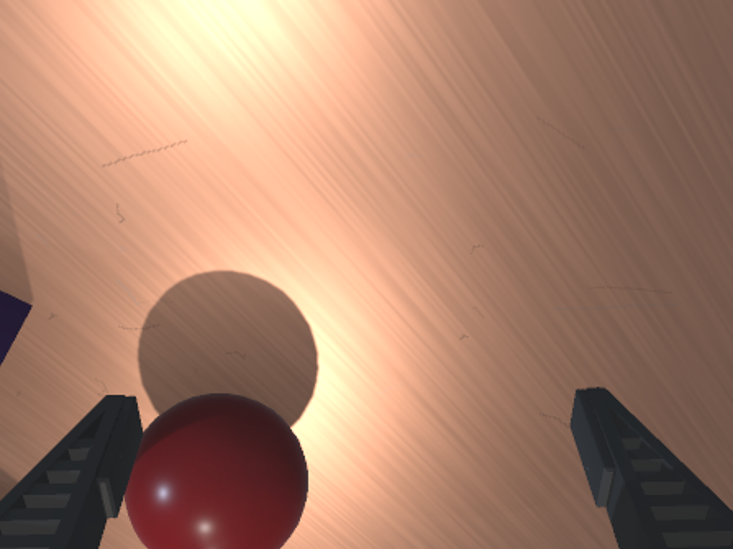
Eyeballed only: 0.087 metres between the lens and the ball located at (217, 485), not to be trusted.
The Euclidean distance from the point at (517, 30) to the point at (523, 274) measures 0.057 metres.
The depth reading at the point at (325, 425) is 0.22 metres.
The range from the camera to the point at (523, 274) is 0.196 metres.
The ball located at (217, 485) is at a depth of 0.18 metres.
